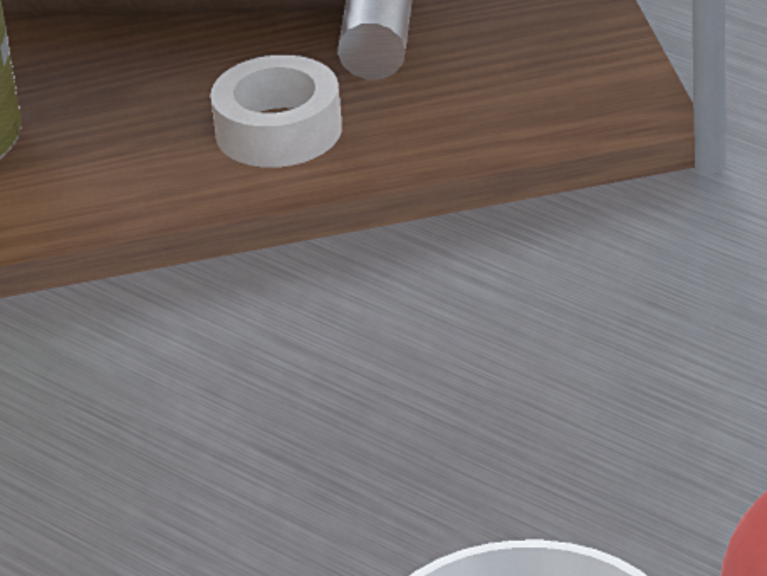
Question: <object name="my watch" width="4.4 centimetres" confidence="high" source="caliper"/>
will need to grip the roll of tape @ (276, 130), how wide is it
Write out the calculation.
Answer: Distance from the camera ≈ 120.2 cm
Endpoints: (213, 117), (340, 105)
Apparent size = √((340 - 213)² + (117 - 105)²) = 128 px
Focal length ≈ 3140 px
Real size = distance from the camera · apparent size / focal length = 120.2 · 128 / 3140 = 4.9 cm
